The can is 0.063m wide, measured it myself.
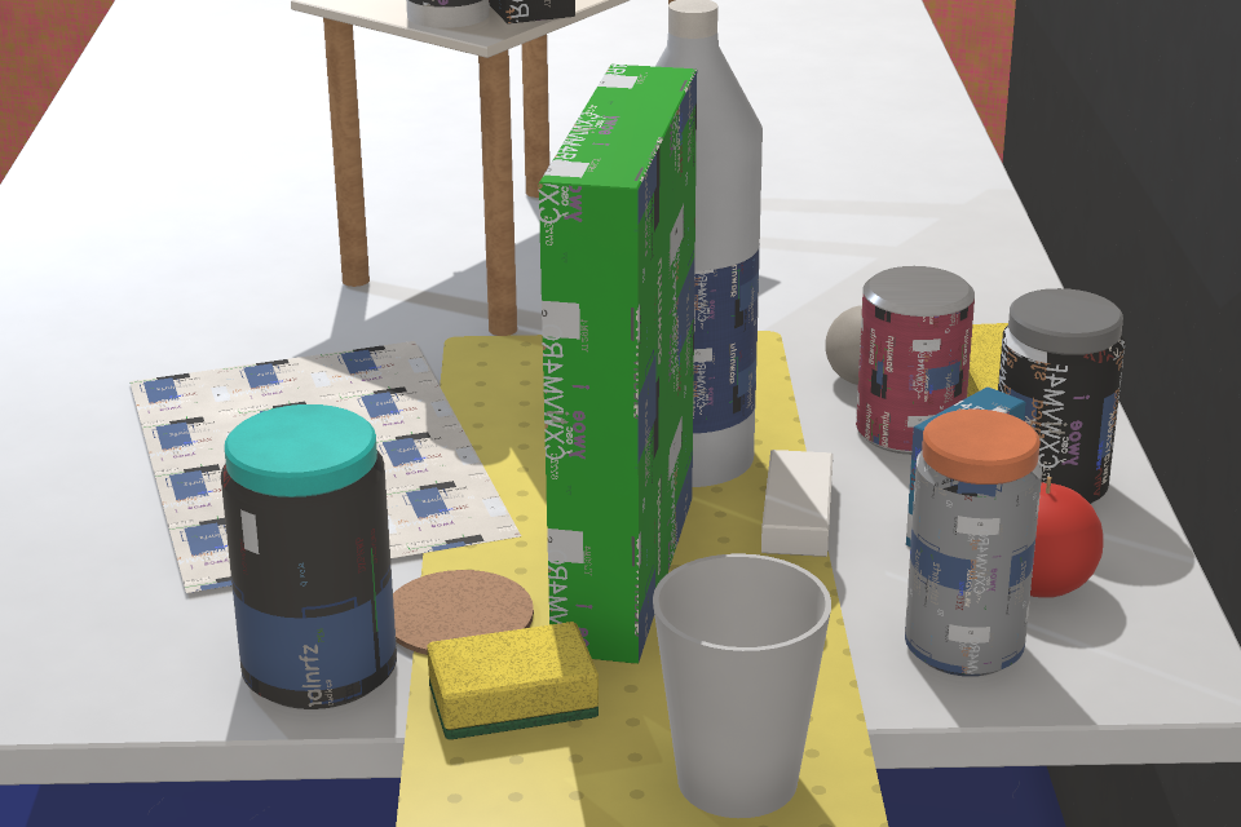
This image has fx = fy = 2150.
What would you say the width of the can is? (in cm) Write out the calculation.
Actual size = 6.3 cm (as stated)
Answer: 6.3 cm
